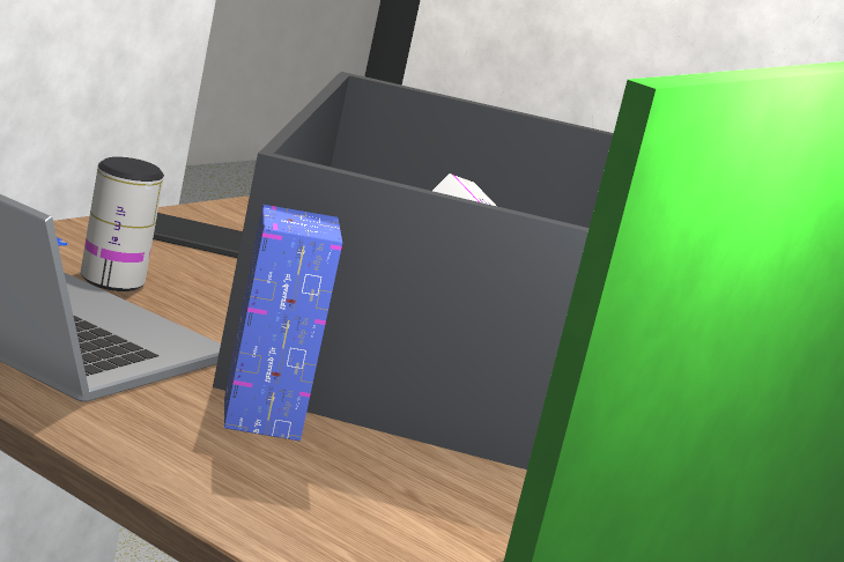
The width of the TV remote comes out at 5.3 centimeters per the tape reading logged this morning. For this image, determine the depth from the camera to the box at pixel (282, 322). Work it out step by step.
True span ≈ 7.1 cm
Opposite edges: (240, 314), (323, 331)
Span in the image = √((323 - 240)² + (331 - 314)²) = 85 px
Focal length ≈ 1990 px
Depth = focal length × true span / span in the image = 1990 × 7.1 / 85 = 166.2 cm
